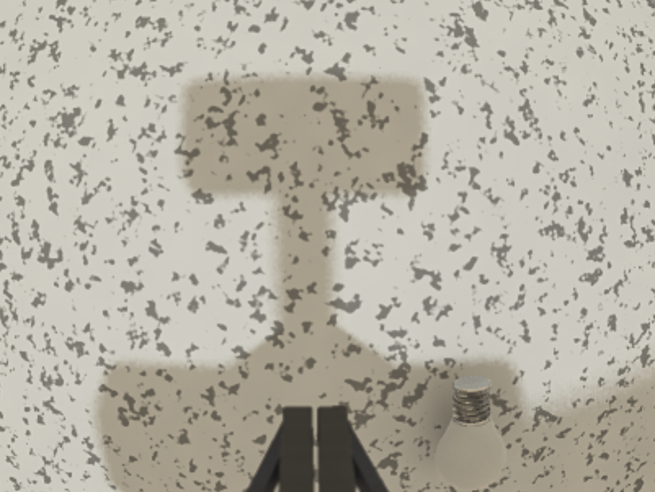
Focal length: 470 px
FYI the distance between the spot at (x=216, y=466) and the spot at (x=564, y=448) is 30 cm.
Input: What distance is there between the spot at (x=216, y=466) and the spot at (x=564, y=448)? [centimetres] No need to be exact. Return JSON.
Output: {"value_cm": 30}
